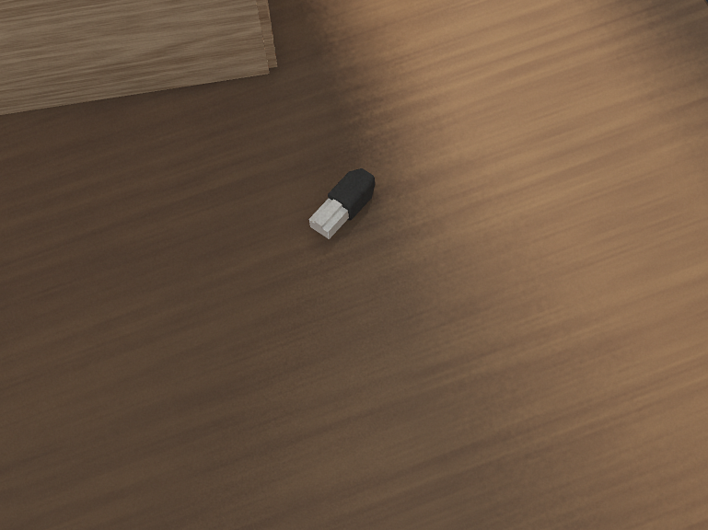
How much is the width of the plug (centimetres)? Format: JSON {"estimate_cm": 1.6}
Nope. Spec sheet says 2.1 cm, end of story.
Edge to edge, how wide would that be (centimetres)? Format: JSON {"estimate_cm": 2.1}
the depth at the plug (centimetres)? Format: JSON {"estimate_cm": 90.1}
